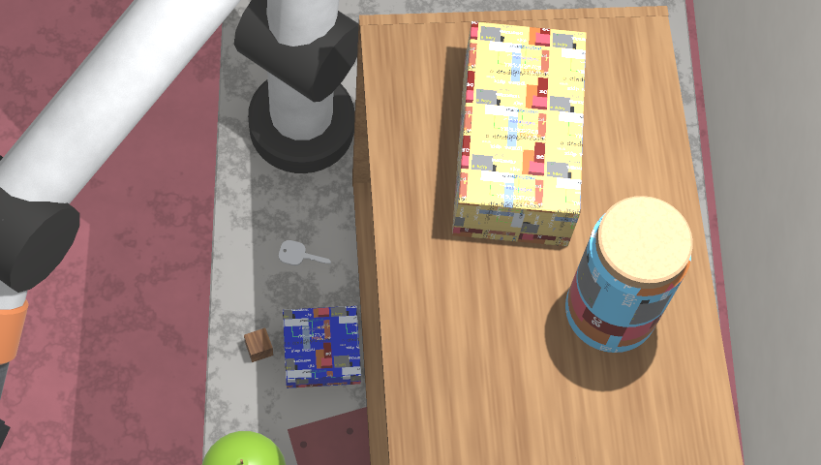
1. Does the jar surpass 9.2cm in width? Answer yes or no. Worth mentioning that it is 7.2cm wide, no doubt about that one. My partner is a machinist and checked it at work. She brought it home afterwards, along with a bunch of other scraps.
No
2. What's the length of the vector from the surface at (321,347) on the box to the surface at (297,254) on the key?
11.9cm
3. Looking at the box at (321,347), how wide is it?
7.4cm
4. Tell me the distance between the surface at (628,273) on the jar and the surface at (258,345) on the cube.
54.2cm
